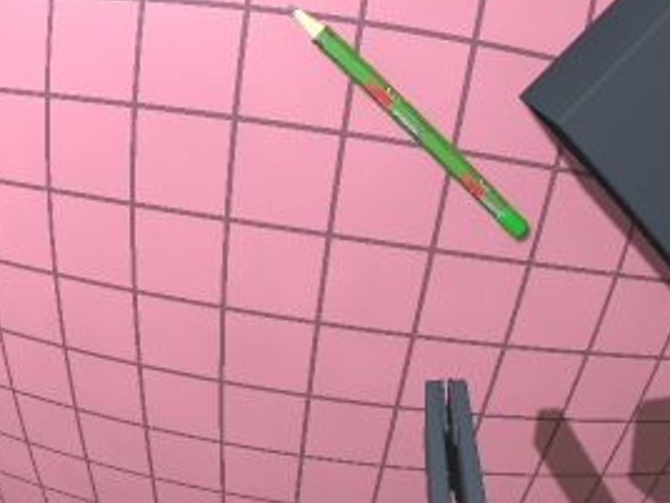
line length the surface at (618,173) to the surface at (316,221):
5 in
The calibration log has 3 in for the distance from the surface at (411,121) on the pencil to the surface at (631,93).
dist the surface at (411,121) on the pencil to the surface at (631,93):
3 in
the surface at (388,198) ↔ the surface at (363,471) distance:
6 in
